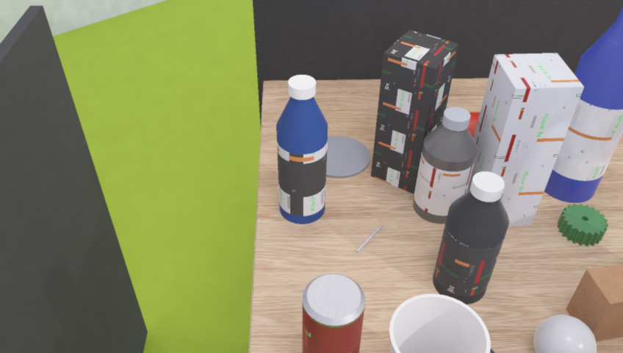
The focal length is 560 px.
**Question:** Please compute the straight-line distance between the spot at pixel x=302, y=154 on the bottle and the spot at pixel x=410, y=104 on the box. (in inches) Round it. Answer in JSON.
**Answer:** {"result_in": 6}

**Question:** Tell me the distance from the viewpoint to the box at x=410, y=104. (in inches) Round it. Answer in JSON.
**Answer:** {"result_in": 27}

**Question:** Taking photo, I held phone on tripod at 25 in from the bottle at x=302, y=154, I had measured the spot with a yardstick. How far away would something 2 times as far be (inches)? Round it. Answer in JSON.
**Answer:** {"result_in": 50}

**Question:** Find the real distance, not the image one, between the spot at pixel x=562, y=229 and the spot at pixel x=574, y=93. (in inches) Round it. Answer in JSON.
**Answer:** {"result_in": 8}

